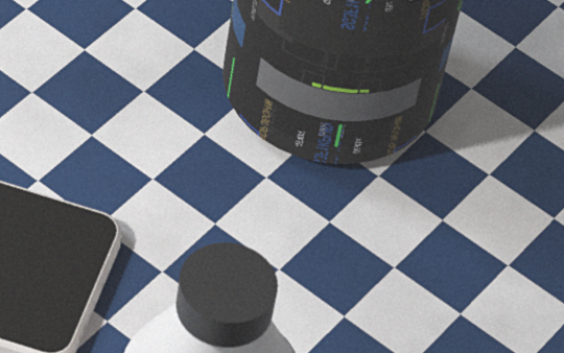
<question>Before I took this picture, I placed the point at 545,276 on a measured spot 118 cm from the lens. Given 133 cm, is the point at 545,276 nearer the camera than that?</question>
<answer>Yes.</answer>
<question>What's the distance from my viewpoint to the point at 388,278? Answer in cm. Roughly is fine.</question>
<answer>117</answer>
